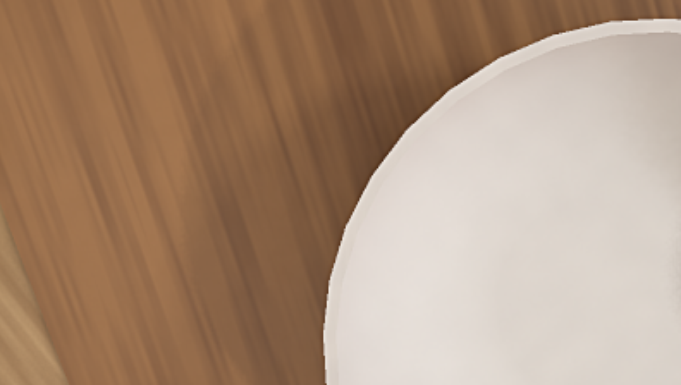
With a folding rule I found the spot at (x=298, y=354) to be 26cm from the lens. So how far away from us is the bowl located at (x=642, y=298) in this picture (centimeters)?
approx. 25cm
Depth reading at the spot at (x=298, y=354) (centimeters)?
26cm
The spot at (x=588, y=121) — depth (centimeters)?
approx. 23cm
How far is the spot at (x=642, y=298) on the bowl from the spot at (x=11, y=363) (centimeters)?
approx. 19cm
